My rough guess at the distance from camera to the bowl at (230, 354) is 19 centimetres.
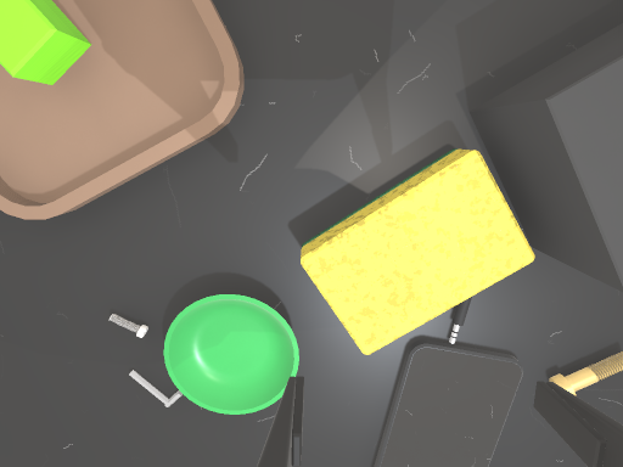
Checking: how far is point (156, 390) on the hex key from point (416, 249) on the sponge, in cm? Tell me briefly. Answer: ~19 centimetres
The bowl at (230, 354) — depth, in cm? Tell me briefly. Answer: About 25 centimetres.
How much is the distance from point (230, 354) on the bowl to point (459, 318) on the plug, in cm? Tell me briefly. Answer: About 15 centimetres, straight-line.
